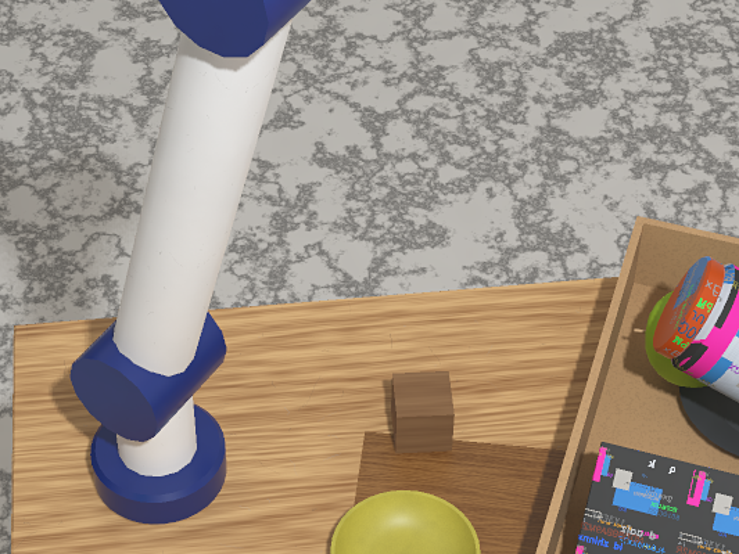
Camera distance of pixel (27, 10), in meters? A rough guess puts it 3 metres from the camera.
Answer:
3.28m
